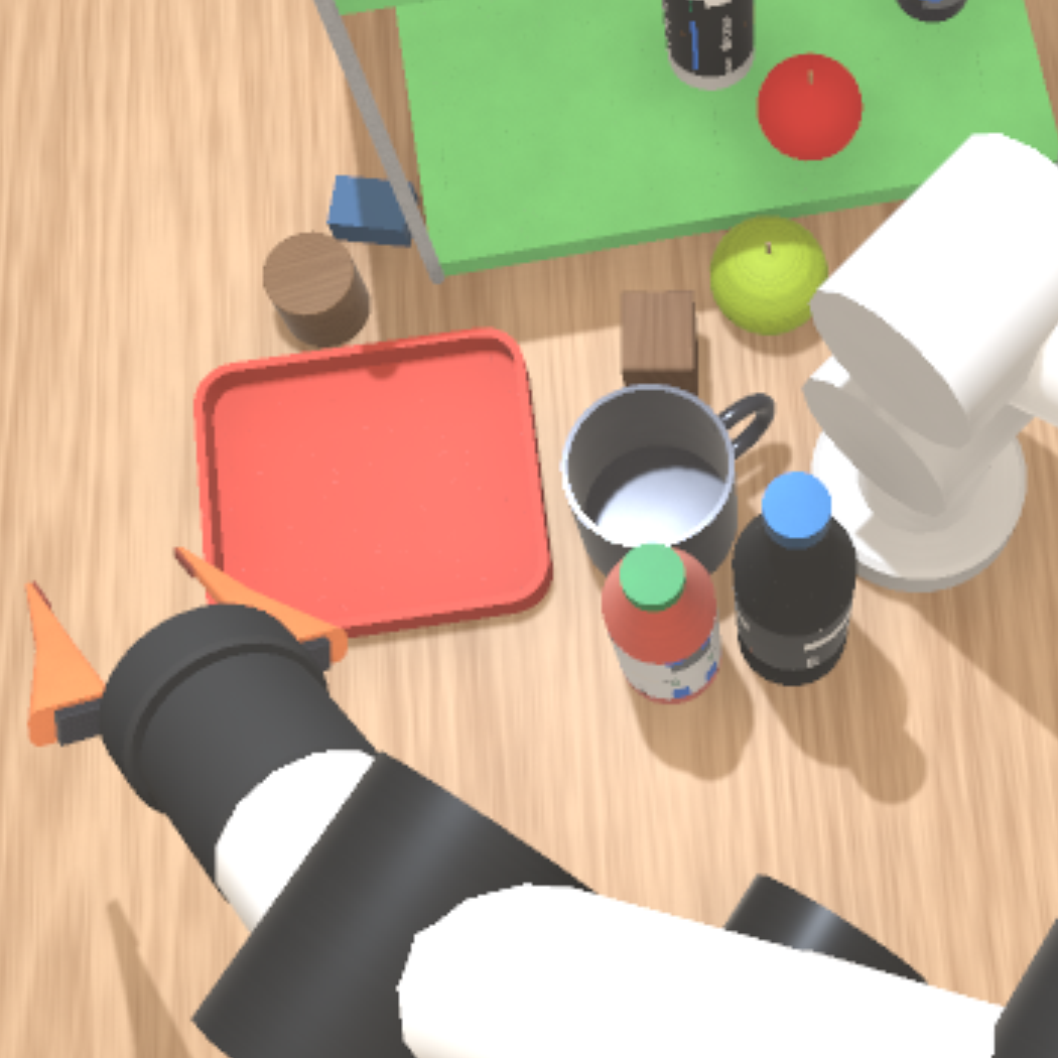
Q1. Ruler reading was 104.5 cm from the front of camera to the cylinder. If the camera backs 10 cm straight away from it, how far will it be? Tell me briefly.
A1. That comes to 114.5 cm.

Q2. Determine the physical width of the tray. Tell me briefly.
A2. 19 cm

